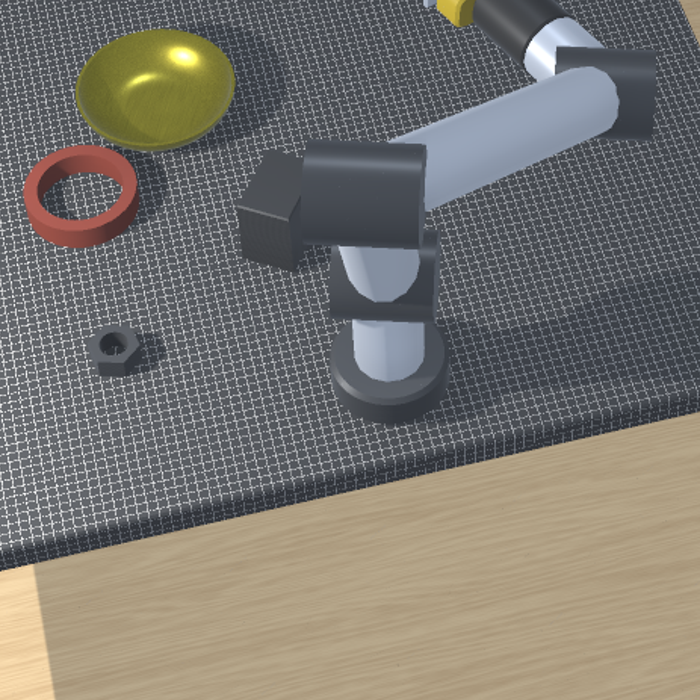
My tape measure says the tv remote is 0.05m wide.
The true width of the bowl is 0.14m.
